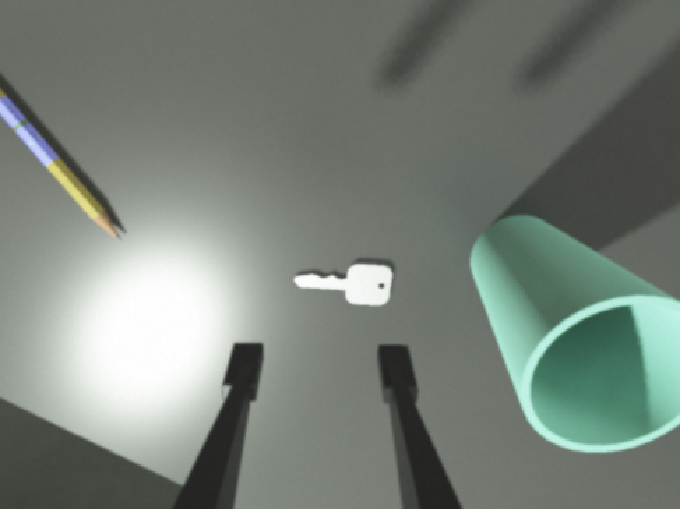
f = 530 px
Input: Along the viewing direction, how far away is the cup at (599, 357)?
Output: 234 mm
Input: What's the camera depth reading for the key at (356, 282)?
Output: 286 mm
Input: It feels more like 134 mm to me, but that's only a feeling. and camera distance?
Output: 286 mm
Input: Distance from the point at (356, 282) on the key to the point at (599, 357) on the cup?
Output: 119 mm
